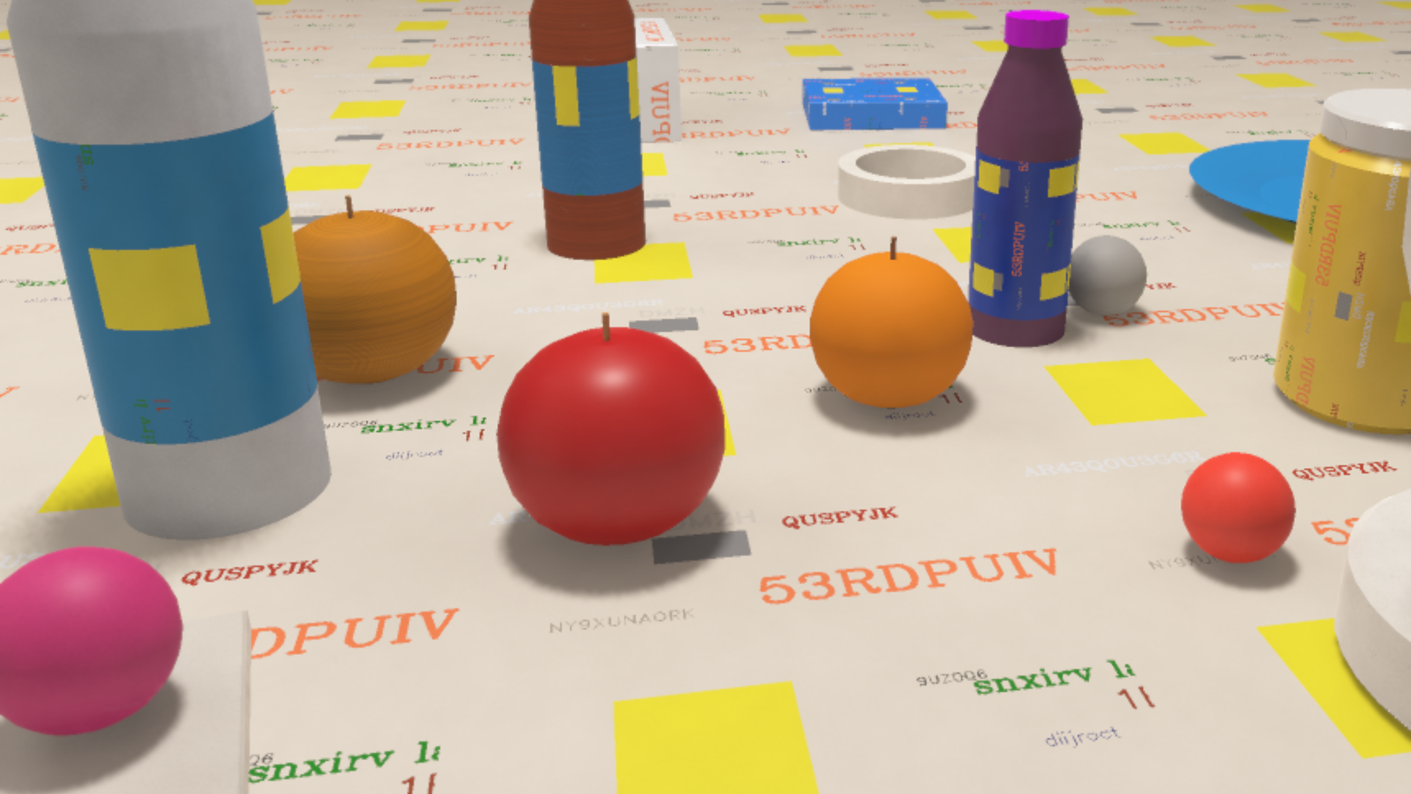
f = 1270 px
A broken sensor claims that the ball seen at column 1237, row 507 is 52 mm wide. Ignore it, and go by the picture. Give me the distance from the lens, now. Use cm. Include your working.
True size ≈ 3.9 cm
Edge pixels: (1198, 467), (1279, 549)
Size in pixels = √((1279 - 1198)² + (549 - 467)²) = 115 px
Depth = focal length · true size / size in pixels = 1270 · 3.9 / 115 = 43.1 cm
